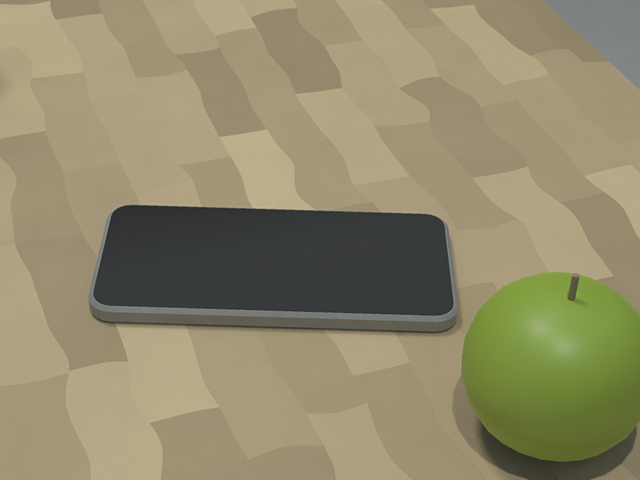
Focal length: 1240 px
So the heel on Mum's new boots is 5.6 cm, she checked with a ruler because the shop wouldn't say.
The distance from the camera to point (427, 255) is 52.5 cm.
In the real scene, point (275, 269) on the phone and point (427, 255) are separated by 6.5 cm, point to point.
